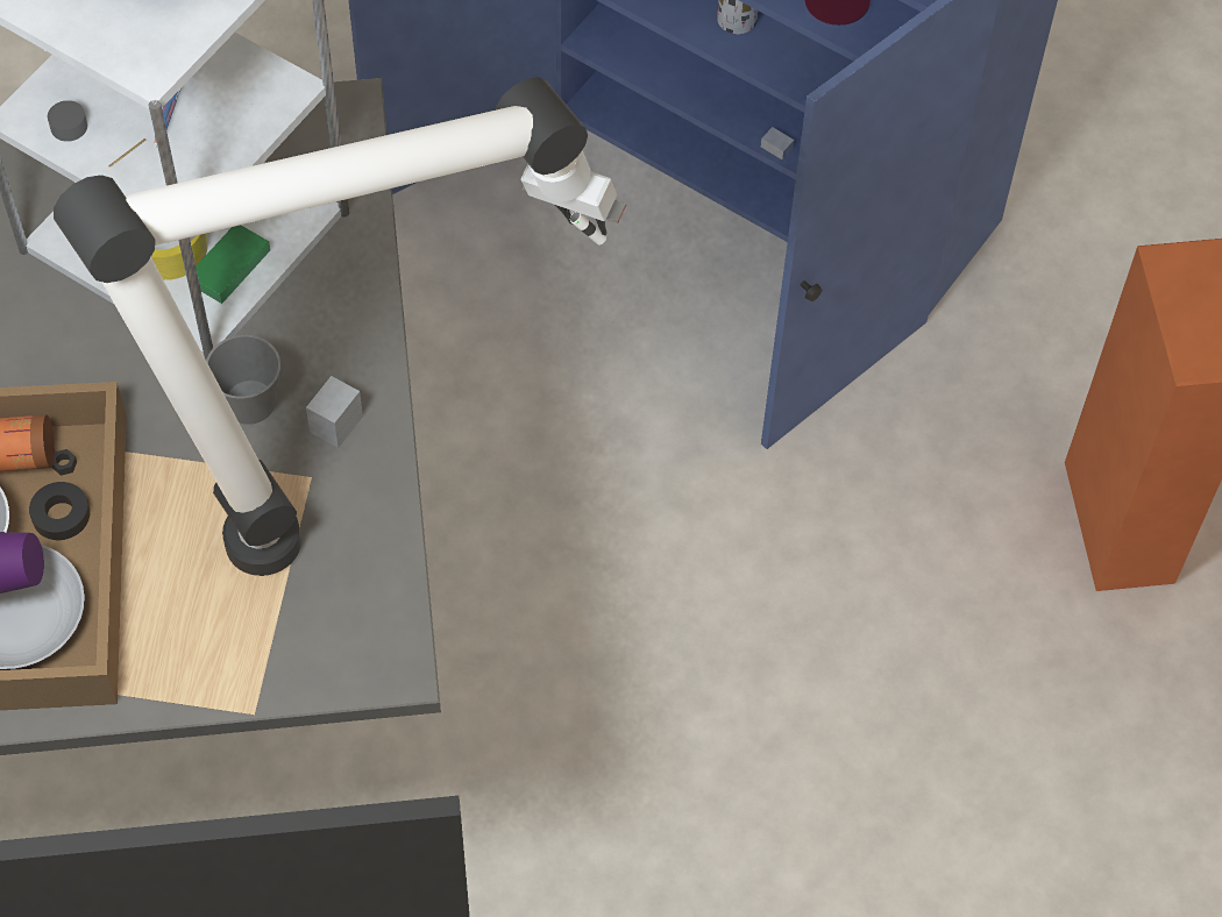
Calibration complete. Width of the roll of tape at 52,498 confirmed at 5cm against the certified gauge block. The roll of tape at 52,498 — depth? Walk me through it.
True size = 5.0 cm, as given
Endpoints: (31, 520), (87, 501)
Apparent size = sqrt((87 - 31)^2 + (520 - 501)^2) = 59 px
Focal length ≈ 2520 px
Distance = focal length * true size / apparent size = 2520 * 5.0 / 59 = 213.6 cm
